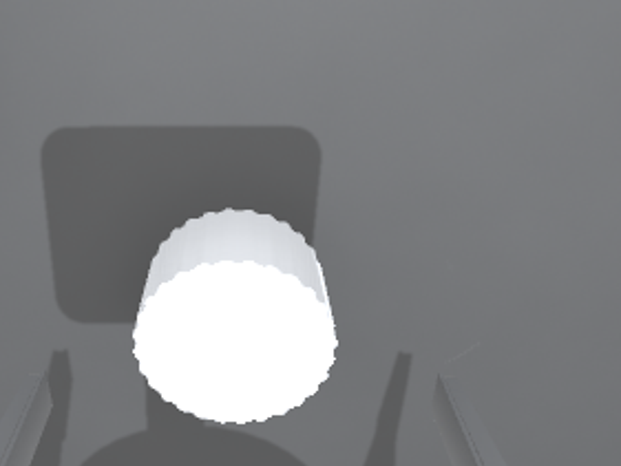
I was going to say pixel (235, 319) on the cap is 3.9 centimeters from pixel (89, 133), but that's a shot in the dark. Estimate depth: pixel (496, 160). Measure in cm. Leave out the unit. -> 13.2
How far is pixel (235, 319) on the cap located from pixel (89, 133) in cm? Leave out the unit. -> 4.9
